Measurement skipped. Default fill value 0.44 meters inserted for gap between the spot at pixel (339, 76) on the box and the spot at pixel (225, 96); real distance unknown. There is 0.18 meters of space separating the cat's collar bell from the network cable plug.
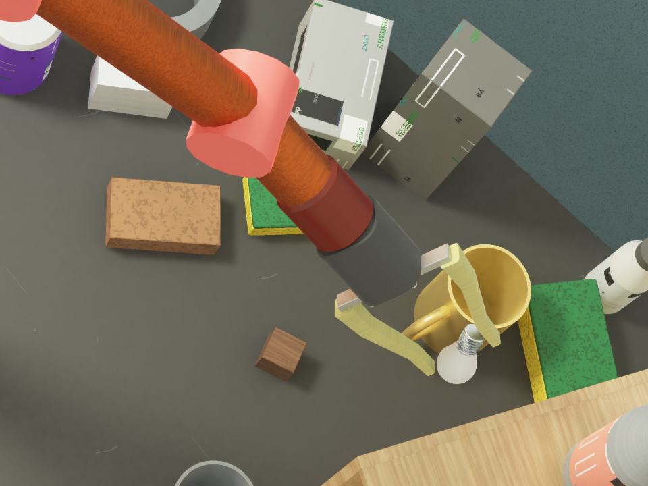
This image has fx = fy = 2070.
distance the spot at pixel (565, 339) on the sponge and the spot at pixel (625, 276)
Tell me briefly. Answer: 0.08 meters or so.
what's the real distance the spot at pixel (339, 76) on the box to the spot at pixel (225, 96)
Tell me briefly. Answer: Close to 0.61 meters.
